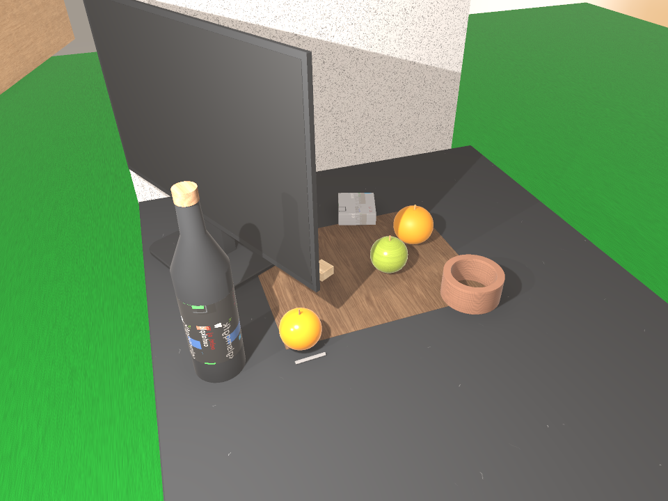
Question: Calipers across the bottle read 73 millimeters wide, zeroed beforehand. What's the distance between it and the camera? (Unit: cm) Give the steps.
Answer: True size = 7.3 cm, as given
Opposite edges: (174, 287), (232, 275)
Size in pixels = √((232 - 174)² + (287 - 275)²) = 59 px
Focal length ≈ 530 px
Depth = focal length × true size / size in pixels = 530 × 7.3 / 59 = 65.6 cm
